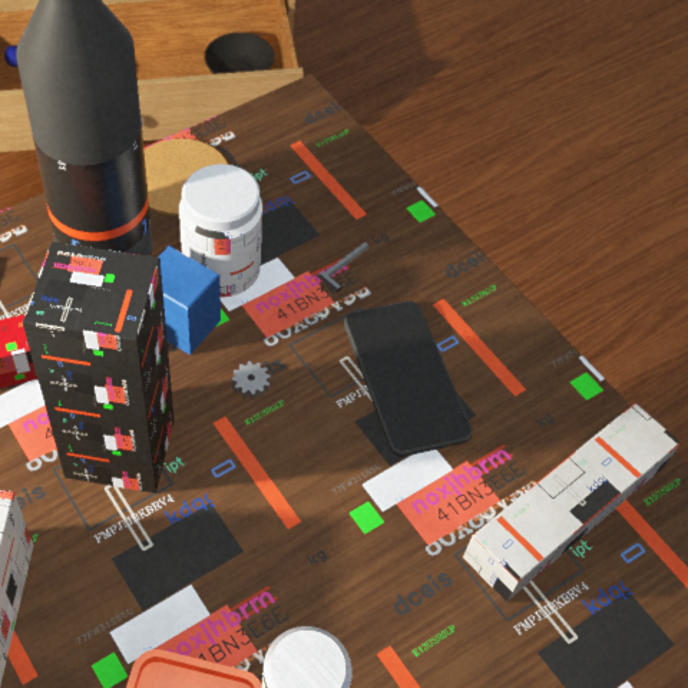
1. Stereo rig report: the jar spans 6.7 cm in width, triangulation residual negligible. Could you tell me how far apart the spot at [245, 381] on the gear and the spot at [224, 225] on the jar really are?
13.1 cm.
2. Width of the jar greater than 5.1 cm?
Yes.
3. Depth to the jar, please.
90 cm.
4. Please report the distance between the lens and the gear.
92.2 cm.
